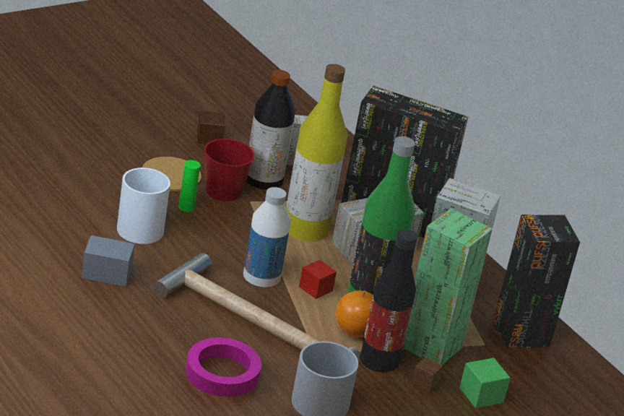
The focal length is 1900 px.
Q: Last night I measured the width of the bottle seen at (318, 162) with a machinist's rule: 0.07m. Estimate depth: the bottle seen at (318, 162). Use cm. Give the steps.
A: Actual size: about 7.0 cm (as stated)
Edges: (297, 148), (343, 156)
Size in pixels = sqrt((343 - 297)^2 + (156 - 148)^2) = 47 px
Distance from the camera = focal length * actual size / size in pixels = 1900 * 7.0 / 47 = 283.0 cm
